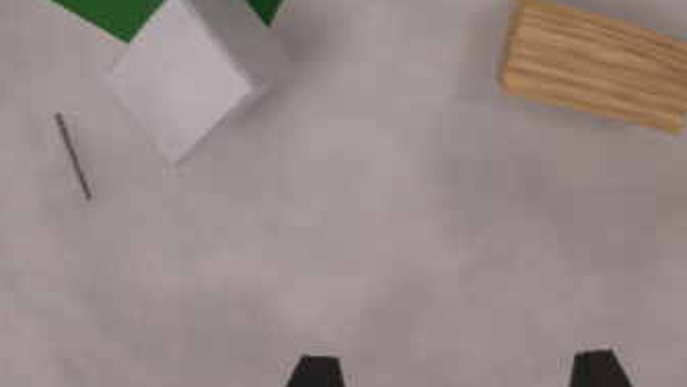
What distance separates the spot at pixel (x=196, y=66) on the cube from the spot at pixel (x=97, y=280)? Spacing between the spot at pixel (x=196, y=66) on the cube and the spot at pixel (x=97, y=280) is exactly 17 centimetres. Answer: 17 centimetres
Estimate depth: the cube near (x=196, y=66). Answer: 14.4 centimetres
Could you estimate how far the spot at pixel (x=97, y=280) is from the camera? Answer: 25.4 centimetres
